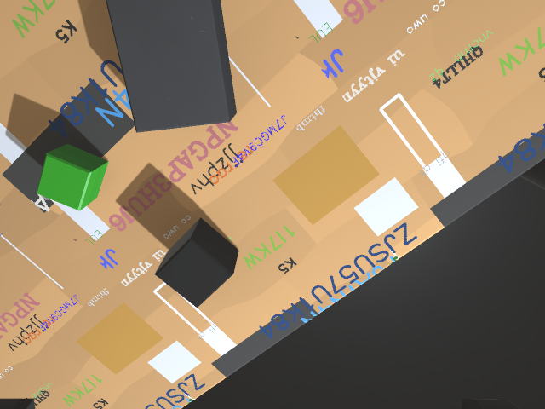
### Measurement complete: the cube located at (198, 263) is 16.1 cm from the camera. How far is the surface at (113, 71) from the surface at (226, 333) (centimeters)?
12.6

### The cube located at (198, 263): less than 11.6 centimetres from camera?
No.

